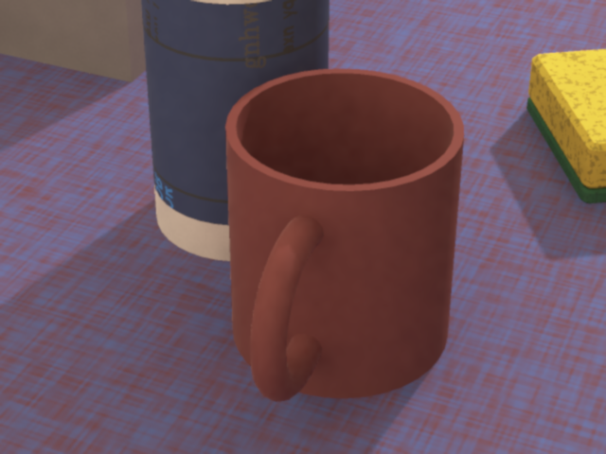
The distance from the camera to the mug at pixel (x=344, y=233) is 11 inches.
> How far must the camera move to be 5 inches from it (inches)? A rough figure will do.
6 inches.
